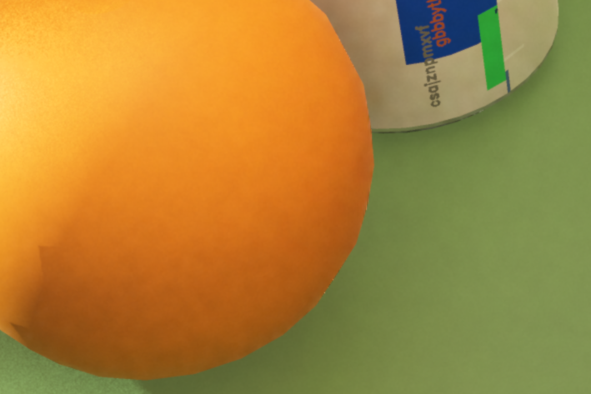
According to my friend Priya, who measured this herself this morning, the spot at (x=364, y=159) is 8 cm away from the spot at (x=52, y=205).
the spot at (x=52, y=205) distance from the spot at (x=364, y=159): 8 cm
